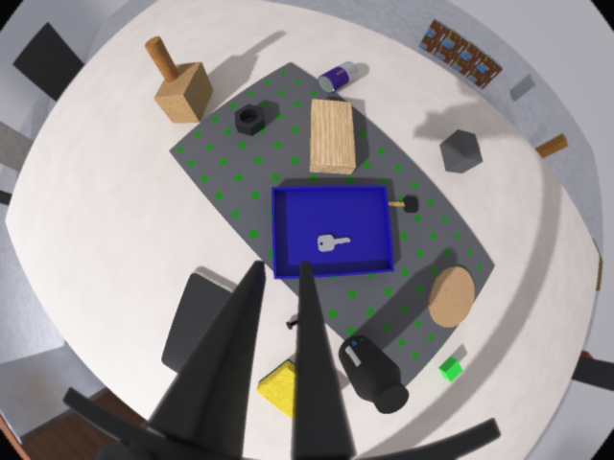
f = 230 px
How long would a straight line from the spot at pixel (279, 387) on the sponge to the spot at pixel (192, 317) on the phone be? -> Around 0.137 metres.
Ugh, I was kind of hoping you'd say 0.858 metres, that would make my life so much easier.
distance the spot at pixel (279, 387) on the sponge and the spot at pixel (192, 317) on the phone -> Around 0.137 metres.
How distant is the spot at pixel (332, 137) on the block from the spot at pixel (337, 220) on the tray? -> Around 0.105 metres.
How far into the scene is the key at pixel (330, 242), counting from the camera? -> Around 0.268 metres.
